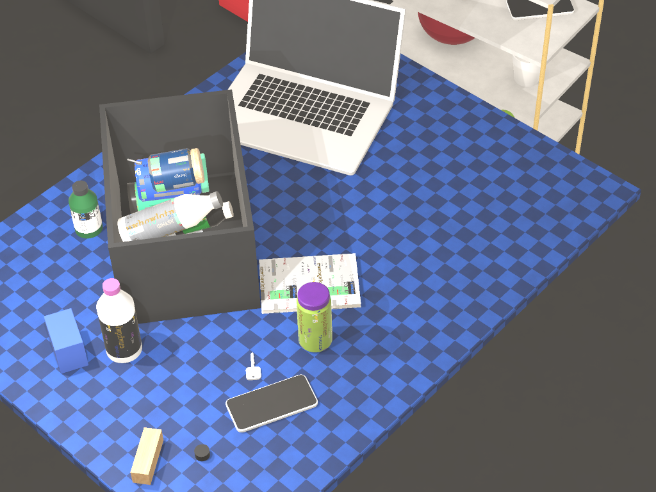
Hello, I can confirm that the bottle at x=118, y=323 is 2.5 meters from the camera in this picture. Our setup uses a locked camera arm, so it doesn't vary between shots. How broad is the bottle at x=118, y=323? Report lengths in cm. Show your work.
Depth = 250.0 cm (from the question)
Endpoints: (100, 324), (136, 316)
Size in pixels = sqrt((136 - 100)**2 + (324 - 316)**2) = 37 px
Focal length ~ 1400 px
True size = depth * size in pixels / focal length = 250.0 * 37 / 1400 = 6.6 cm
